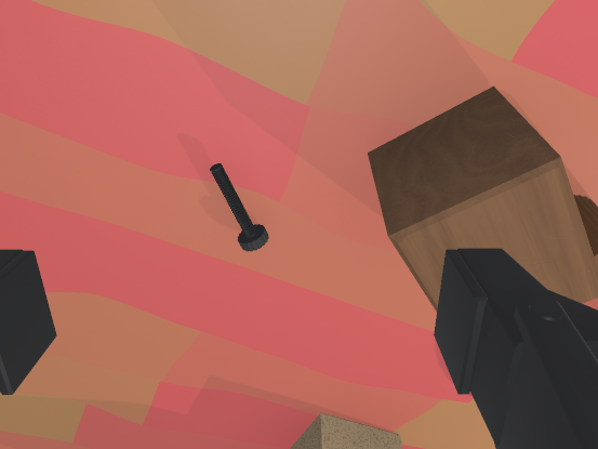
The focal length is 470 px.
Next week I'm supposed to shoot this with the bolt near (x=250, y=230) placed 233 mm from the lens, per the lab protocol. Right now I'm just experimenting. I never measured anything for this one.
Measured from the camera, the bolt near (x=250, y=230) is 147 mm away.
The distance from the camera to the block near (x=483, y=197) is 97 mm.
